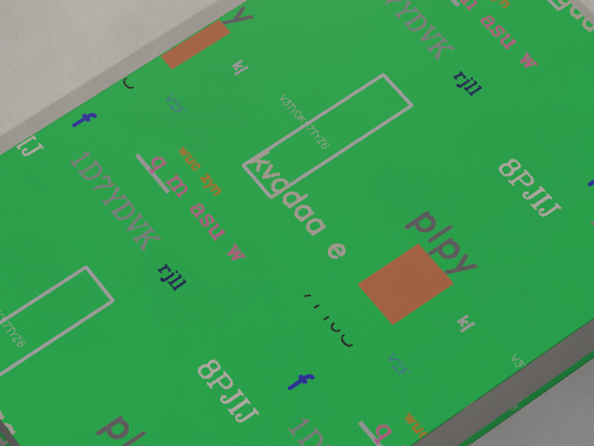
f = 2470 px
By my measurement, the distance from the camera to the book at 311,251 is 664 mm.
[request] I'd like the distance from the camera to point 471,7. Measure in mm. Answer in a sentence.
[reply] The camera is 702 mm from point 471,7.
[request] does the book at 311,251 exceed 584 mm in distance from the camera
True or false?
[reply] True.
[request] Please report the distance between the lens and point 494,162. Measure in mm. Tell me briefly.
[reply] 676 mm.
